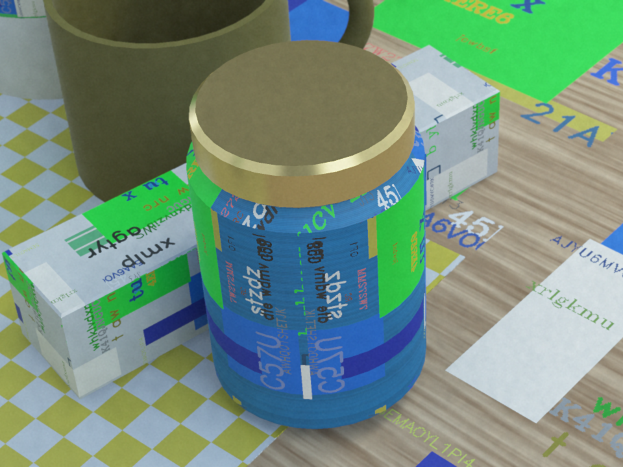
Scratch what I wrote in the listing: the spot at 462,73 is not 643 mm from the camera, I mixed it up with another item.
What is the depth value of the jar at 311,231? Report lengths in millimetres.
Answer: 411 mm
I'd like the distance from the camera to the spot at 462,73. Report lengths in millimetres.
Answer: 547 mm
